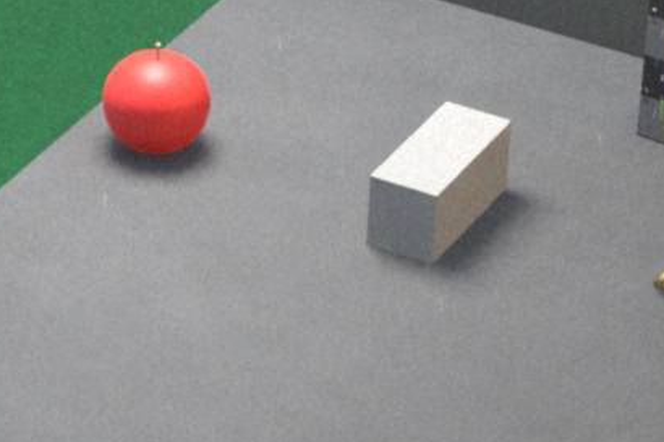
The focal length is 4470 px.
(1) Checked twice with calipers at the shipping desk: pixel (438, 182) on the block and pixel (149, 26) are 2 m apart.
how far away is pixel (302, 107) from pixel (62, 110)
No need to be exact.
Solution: 1.7 m
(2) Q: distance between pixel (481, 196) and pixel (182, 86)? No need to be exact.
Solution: It comes to 0.2 m.
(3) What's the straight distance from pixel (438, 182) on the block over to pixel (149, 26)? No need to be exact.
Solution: Straight line: 2 m.
